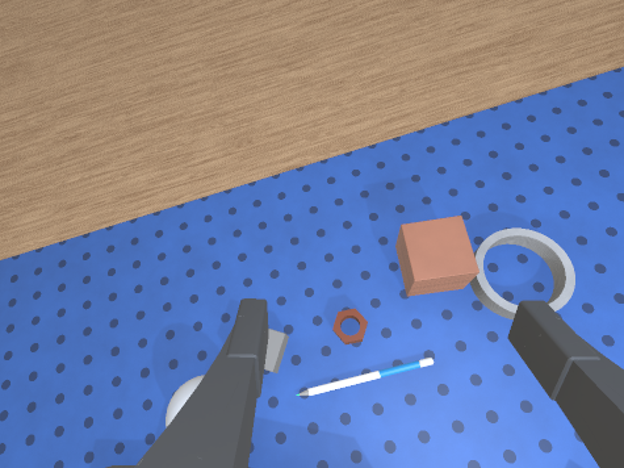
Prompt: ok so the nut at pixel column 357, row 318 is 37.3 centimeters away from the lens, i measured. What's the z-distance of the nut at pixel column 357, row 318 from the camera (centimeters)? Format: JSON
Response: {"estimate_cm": 37.3}

